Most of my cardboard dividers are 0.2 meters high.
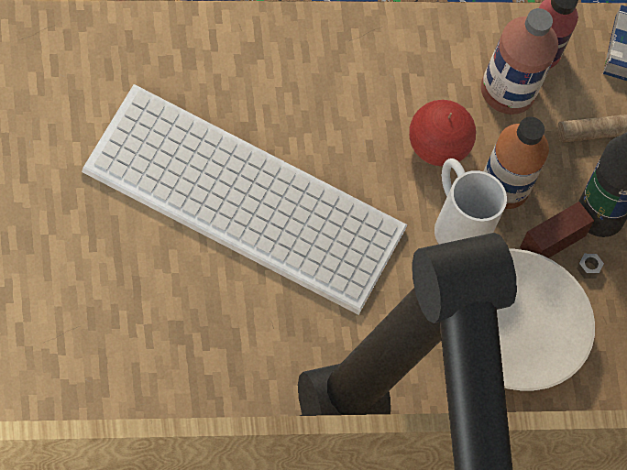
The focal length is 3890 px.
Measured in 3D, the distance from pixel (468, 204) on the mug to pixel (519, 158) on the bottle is 0.1 meters.
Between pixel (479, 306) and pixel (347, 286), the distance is 0.72 meters.
